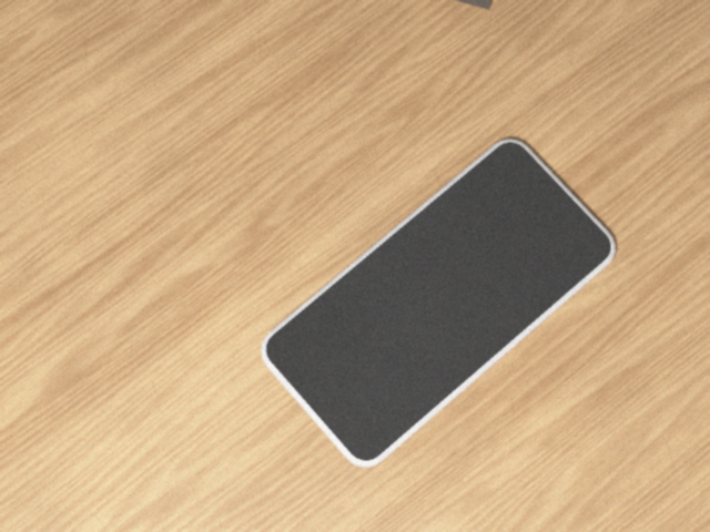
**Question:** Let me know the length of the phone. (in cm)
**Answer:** 16 centimetres

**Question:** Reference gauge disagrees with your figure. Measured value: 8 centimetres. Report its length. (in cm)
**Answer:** 8 centimetres

